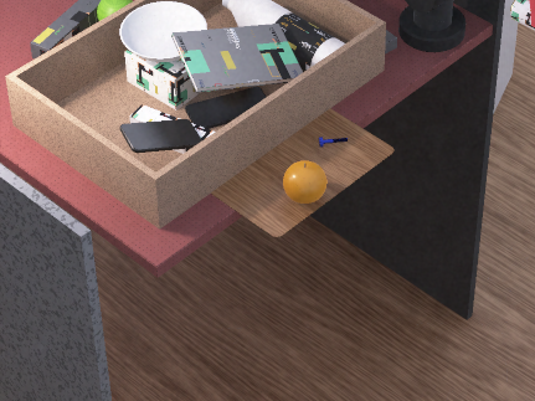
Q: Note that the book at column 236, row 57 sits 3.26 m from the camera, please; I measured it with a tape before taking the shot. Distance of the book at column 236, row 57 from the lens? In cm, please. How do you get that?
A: Distance from the camera: about 326.0 cm, as given
No estimate is needed, so the answer is 326.0 cm.
